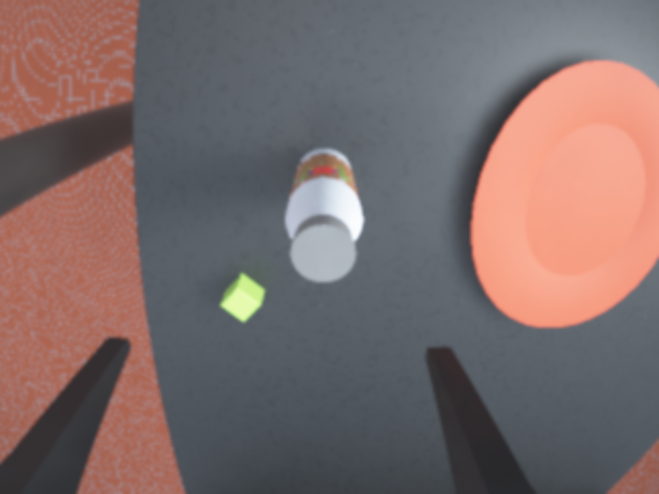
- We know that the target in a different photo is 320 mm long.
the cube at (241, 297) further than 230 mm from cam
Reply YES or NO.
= YES
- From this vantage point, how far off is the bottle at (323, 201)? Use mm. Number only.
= 194
